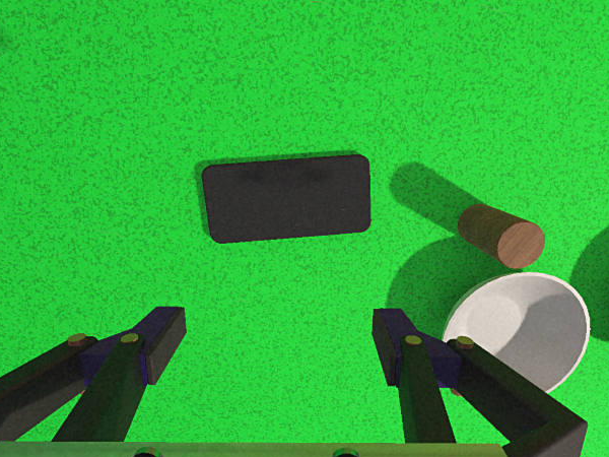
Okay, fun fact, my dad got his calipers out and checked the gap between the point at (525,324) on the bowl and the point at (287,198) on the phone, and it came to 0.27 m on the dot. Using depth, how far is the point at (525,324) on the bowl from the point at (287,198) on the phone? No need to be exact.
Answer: 0.27 m
